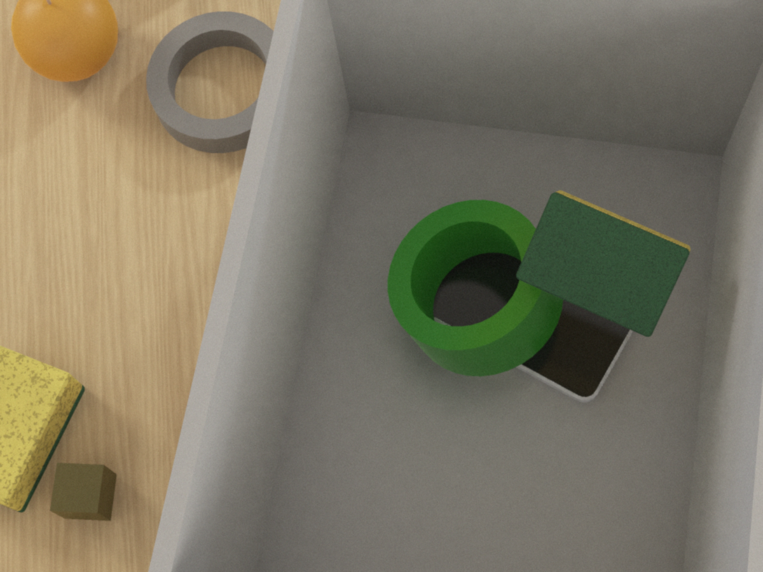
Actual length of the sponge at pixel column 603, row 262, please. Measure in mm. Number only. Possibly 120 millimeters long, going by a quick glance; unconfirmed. 89
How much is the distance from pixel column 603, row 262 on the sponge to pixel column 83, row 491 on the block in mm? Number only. 372
